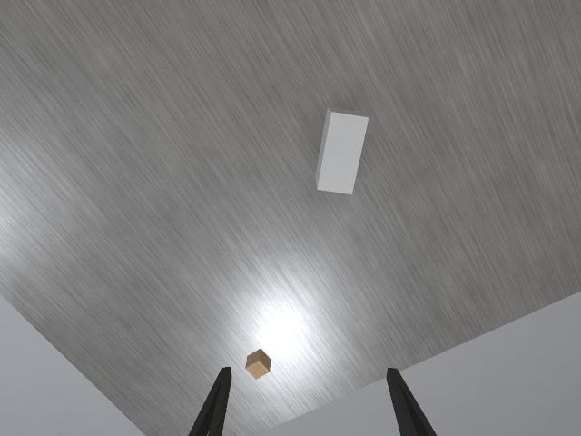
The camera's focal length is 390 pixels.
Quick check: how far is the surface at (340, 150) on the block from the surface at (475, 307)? ~29 centimeters
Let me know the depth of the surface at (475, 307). Somewhere near 50.3 centimeters.
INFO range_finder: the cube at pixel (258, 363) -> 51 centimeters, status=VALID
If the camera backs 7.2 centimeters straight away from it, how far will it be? That would be 58.2 centimeters.
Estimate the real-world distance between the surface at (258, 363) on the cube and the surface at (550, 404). I get 143 centimeters.
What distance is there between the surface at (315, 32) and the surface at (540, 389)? I get 155.1 centimeters.
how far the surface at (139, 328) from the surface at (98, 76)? It comes to 31.8 centimeters.
